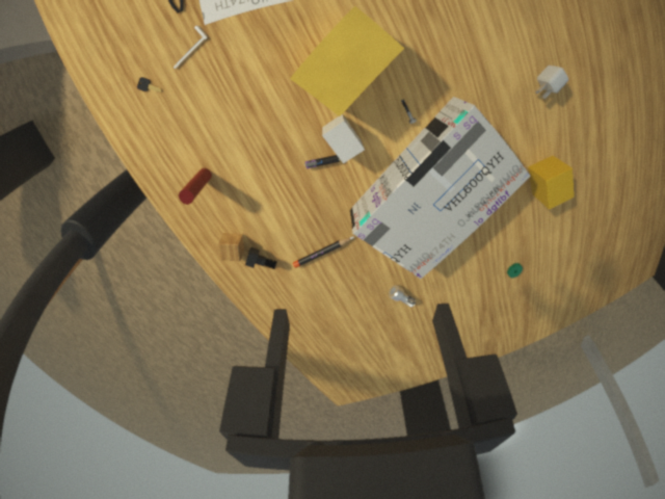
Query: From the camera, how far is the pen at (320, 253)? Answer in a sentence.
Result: Relative to the camera, the pen at (320, 253) sits at a depth of 462 millimeters.
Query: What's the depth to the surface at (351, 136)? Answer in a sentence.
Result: The camera is separated from the surface at (351, 136) by 328 millimeters.
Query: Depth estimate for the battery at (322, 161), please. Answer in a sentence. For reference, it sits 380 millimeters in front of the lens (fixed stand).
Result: Measured from the camera, the battery at (322, 161) is 380 millimeters away.
